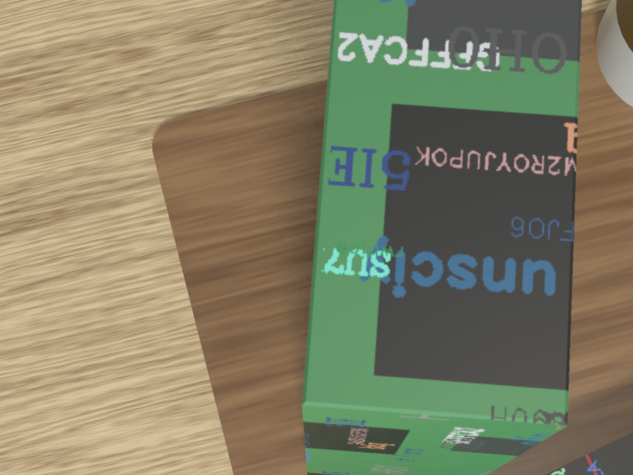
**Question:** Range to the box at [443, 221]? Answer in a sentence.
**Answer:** I'd estimate 330mm.

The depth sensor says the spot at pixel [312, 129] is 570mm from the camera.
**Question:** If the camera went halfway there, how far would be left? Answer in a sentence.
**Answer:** Going by the figure you gave, it's 285mm.

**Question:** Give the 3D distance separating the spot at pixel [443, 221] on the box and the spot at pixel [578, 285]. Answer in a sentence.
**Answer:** It comes to 237mm.

